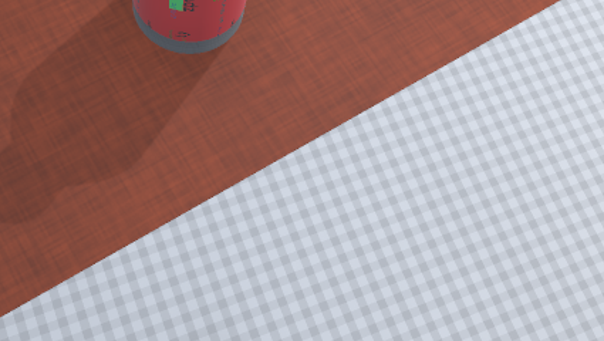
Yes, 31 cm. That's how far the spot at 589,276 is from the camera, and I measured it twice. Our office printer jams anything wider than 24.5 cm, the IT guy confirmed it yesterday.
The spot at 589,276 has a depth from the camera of 31 cm.
